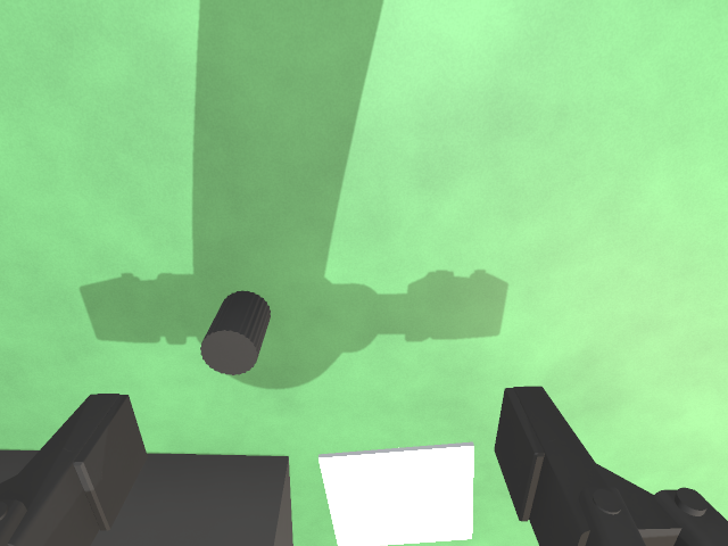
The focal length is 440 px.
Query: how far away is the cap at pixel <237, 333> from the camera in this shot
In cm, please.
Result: 16.3cm.
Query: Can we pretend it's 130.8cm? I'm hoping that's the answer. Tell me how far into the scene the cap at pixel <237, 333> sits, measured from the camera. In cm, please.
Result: 16.3cm.
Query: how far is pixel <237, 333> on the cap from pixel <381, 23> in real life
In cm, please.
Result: 11.8cm.
